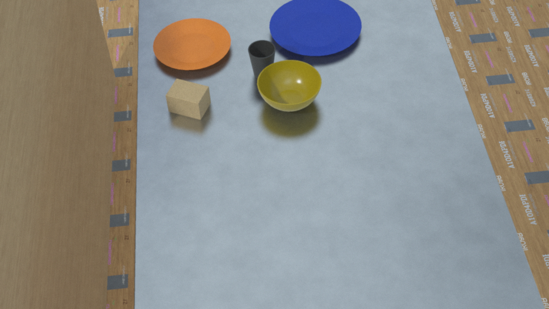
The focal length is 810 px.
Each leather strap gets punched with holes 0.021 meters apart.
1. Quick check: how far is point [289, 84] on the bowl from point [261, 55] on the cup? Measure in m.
Approximately 0.1 meters
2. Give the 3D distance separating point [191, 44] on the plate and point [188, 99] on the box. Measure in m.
Approximately 0.3 meters
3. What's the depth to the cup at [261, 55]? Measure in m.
Approximately 2.1 meters
